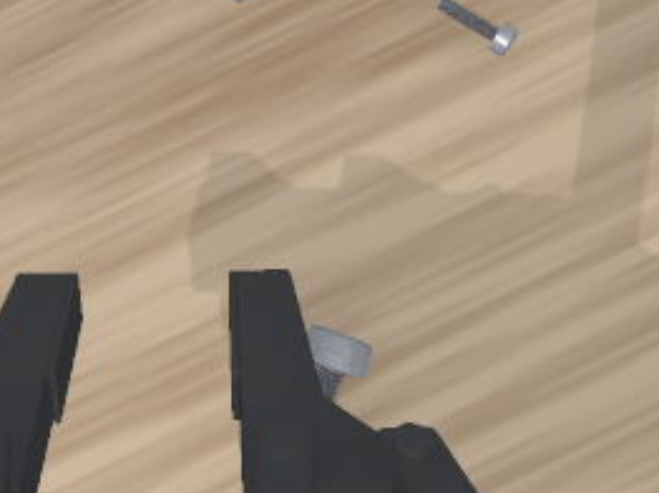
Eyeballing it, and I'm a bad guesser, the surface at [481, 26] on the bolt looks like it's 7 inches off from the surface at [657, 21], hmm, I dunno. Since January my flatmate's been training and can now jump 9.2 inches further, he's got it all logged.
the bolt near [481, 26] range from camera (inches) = 8
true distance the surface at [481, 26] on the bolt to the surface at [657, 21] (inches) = 2
